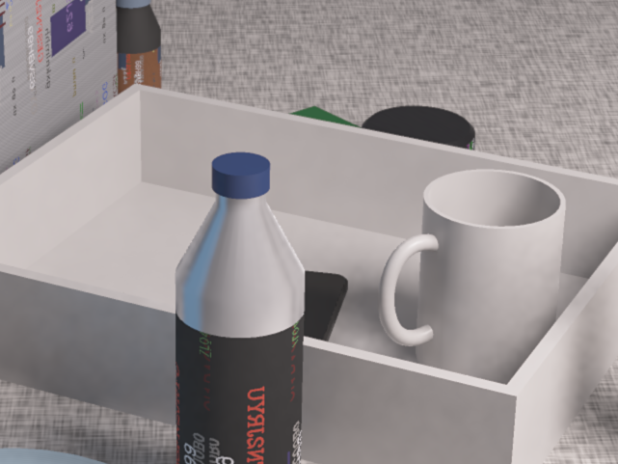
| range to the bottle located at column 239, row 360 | 108.7 cm |
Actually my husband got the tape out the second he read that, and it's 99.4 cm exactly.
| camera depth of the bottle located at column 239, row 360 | 99.4 cm |
